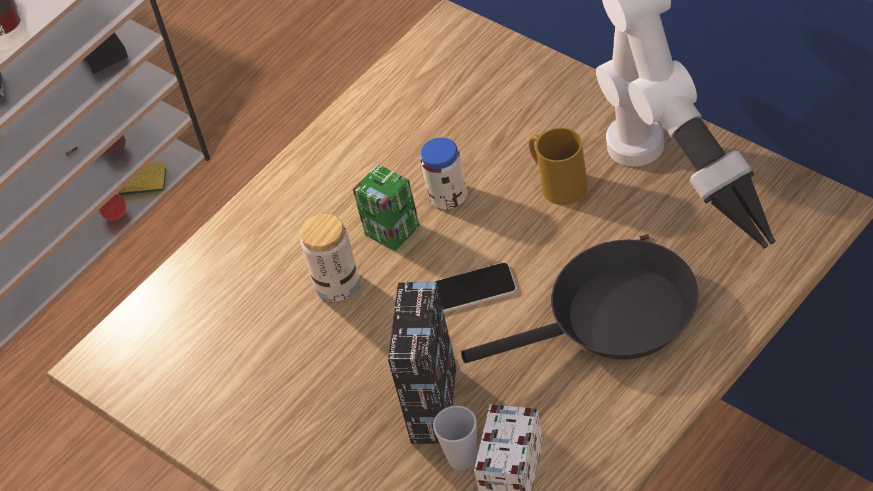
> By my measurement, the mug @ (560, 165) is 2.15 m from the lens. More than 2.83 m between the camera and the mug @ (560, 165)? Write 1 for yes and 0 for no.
0
